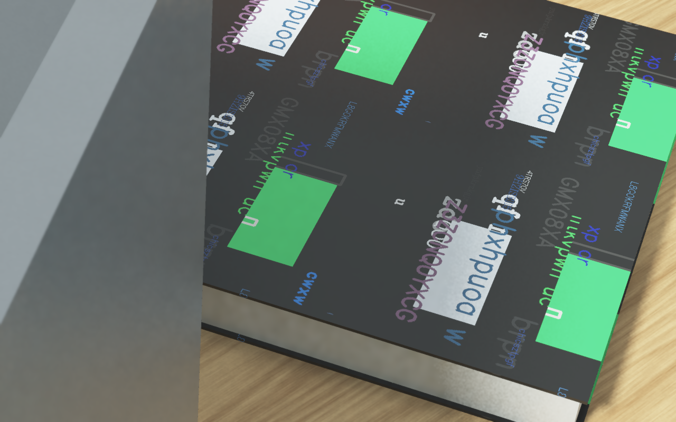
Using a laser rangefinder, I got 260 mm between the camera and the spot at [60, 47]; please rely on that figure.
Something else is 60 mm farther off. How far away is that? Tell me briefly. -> That would be 320 mm.
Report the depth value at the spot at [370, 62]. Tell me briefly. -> The depth is 511 mm.
